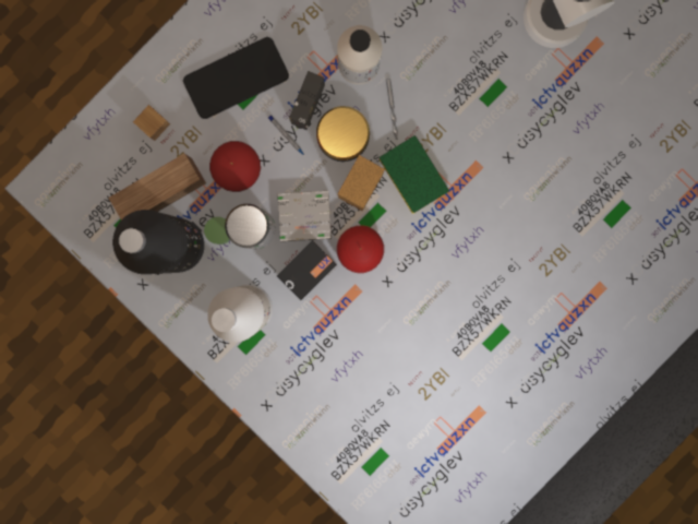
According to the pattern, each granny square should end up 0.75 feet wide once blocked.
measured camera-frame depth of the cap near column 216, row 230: 4.7 feet.
